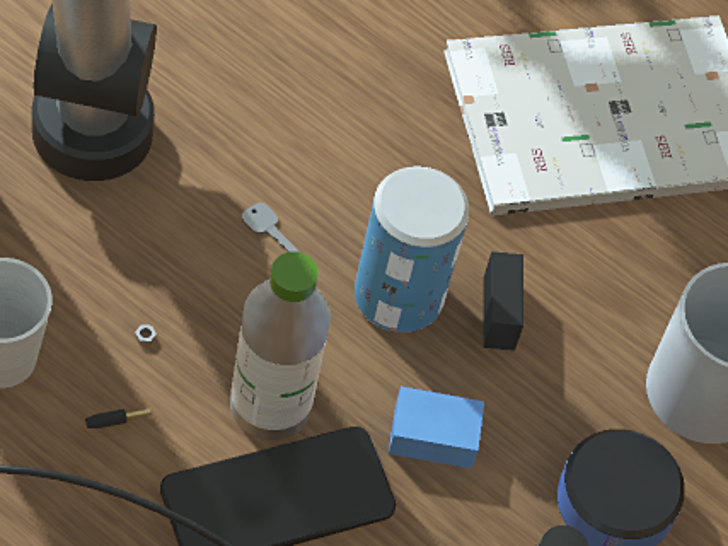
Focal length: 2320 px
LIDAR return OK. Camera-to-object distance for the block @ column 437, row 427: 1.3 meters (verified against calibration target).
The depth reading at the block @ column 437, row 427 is 1.3 meters.
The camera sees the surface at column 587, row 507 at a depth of 1.28 meters.
